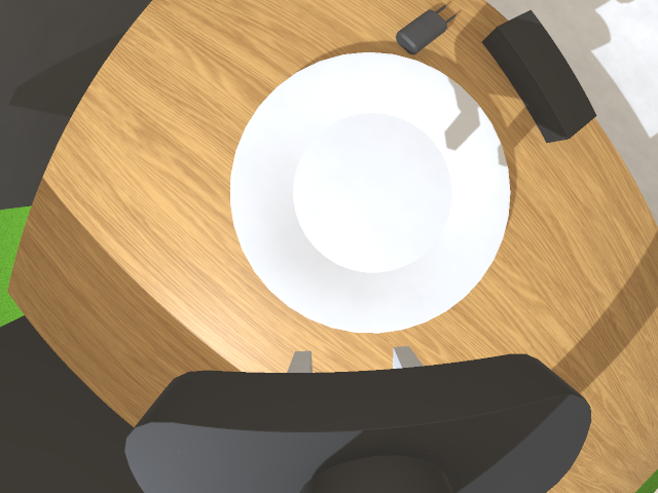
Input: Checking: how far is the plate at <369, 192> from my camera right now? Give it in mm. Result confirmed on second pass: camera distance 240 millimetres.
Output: 240 millimetres.
